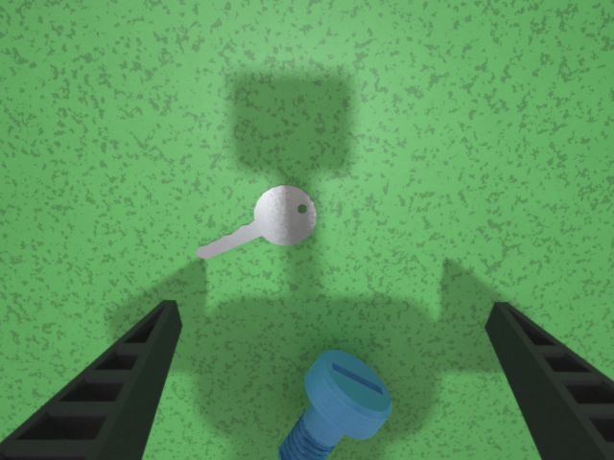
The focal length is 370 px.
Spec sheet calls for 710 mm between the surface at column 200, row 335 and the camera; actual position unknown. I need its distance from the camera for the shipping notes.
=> 176 mm
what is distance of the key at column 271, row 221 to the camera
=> 157 mm
